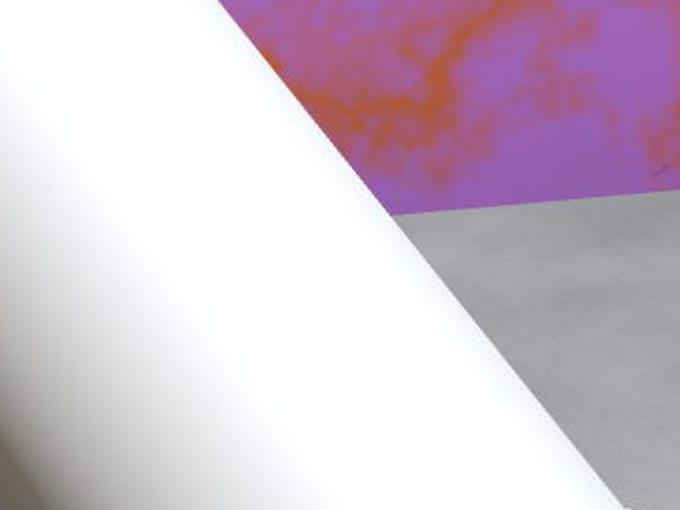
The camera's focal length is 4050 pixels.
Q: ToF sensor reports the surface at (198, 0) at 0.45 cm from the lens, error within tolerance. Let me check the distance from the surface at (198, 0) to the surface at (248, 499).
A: 0.072 metres
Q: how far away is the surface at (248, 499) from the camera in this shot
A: 0.395 metres
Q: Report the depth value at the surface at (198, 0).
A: That 0.45 cm doesn't fit this picture. I'd estimate 0.445 metres.
